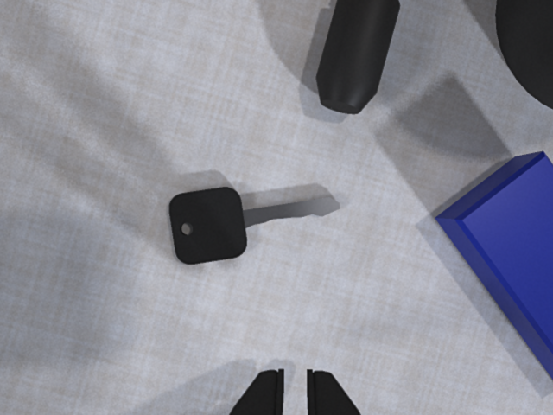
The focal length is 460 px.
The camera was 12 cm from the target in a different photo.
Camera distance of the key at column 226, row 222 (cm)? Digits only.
14.5
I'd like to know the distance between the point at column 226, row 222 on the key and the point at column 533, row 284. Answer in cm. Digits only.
9.4
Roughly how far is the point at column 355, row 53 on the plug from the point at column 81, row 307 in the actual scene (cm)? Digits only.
11.4
